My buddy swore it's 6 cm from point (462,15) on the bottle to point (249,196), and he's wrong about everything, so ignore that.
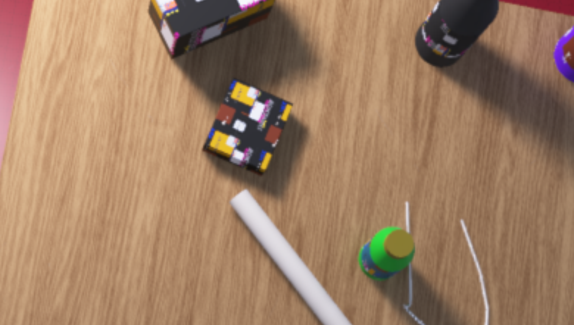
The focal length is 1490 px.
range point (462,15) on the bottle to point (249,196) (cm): 30
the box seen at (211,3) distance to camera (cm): 163
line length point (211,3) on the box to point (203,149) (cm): 16
